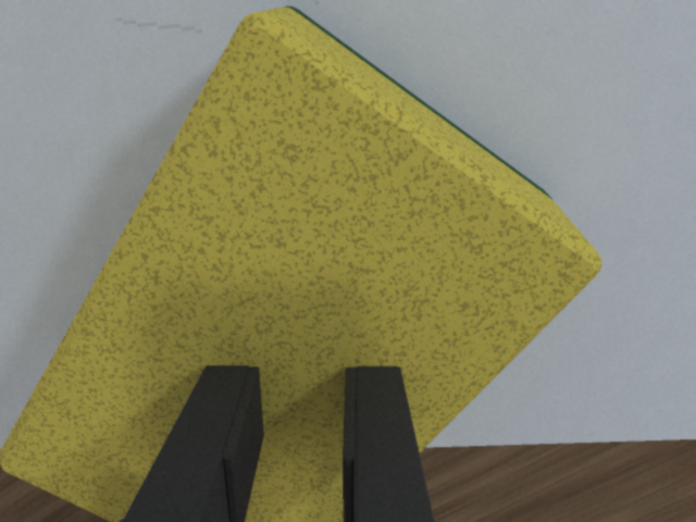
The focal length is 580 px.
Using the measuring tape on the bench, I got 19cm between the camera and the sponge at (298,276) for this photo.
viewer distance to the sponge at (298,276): 19cm
